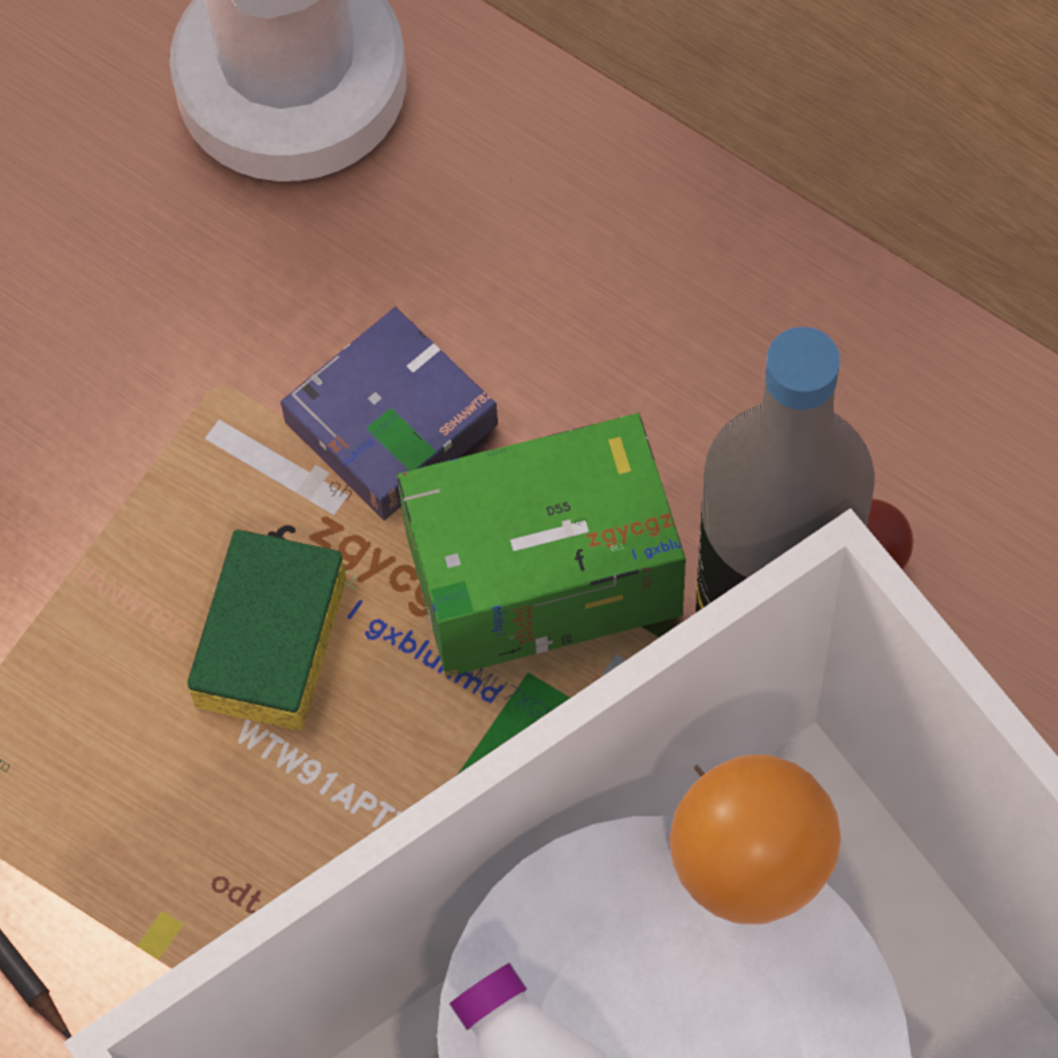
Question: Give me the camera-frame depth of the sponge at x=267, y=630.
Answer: 1.52 meters.

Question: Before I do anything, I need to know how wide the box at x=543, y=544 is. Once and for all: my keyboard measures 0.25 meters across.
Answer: 0.13 meters.

